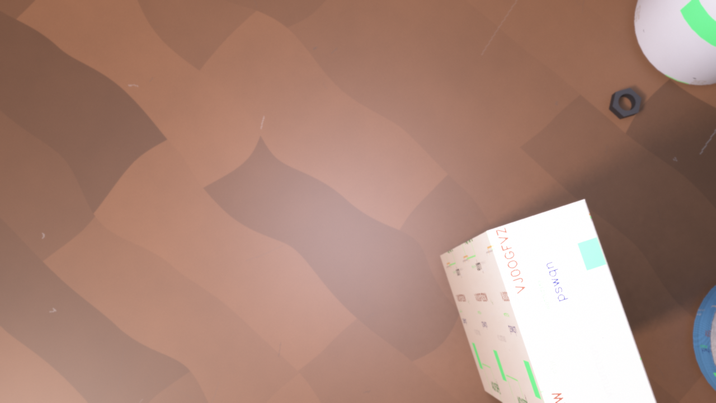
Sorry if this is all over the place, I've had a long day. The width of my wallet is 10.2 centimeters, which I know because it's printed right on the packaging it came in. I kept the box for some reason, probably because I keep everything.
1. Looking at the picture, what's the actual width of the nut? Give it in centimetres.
1.8
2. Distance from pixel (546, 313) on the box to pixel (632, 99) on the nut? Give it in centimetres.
24.3
